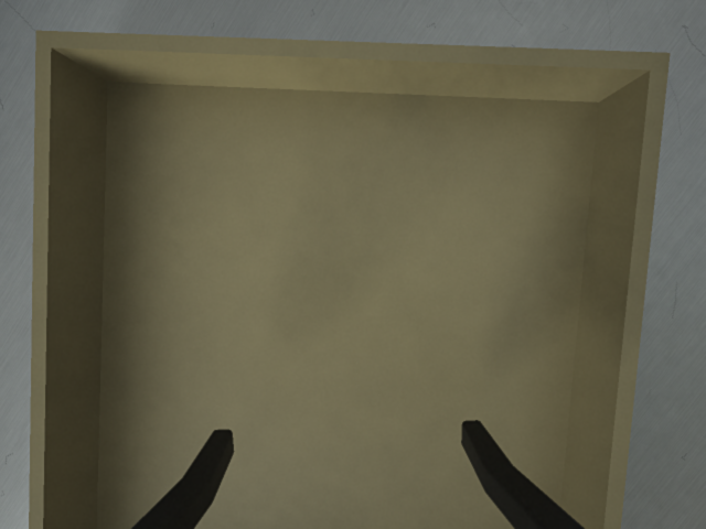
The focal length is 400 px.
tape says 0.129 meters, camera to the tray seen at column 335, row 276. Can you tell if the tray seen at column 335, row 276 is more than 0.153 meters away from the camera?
No.

